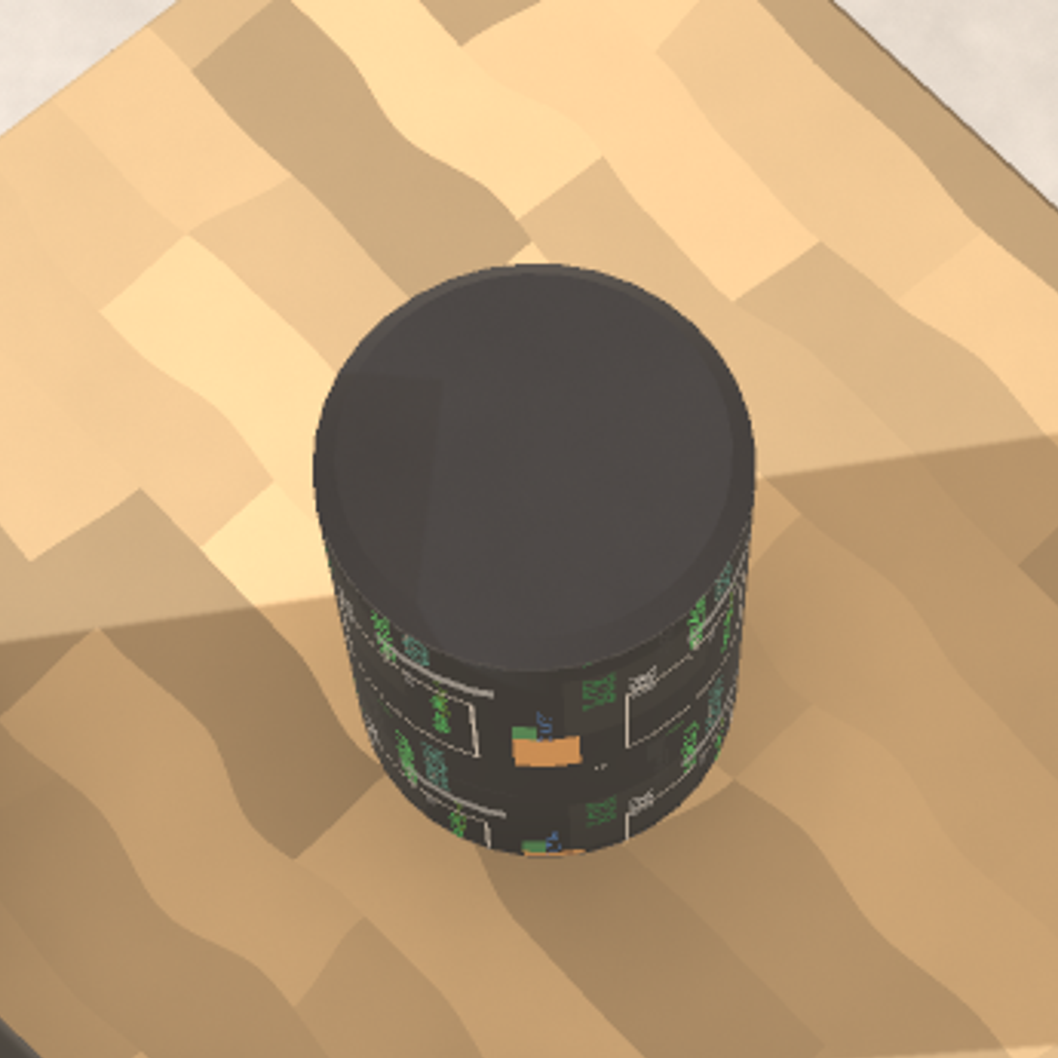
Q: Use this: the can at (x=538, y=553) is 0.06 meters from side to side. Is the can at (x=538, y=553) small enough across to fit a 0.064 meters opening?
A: Yes
